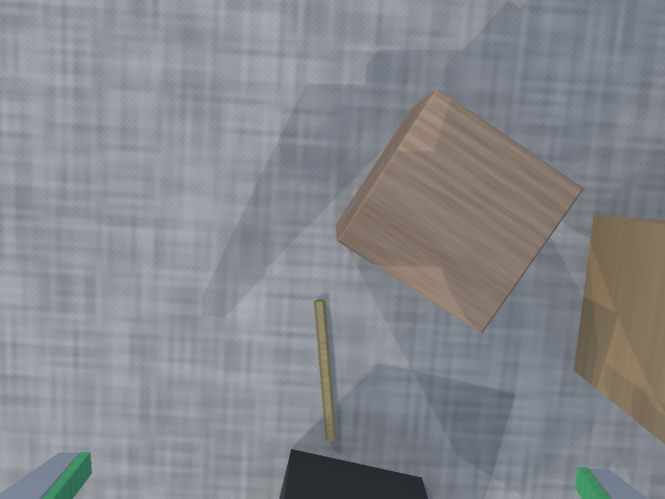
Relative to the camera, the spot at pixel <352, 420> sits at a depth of 159mm.
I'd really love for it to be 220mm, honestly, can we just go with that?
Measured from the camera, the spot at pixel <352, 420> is 159mm away.
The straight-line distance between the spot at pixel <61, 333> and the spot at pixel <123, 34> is 83mm.
